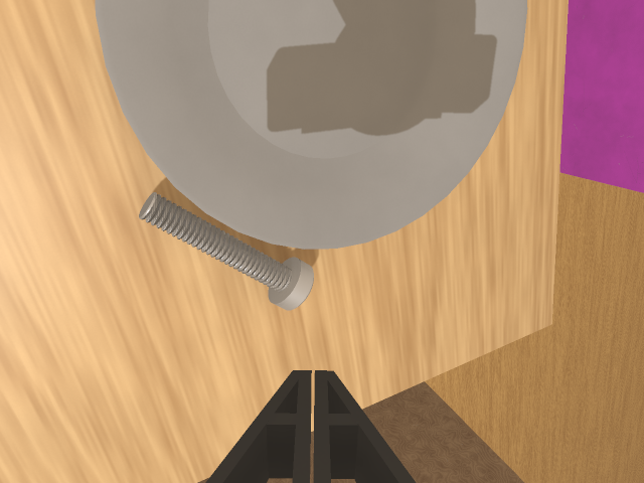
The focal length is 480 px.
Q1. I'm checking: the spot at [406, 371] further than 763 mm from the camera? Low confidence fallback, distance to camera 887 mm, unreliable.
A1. no

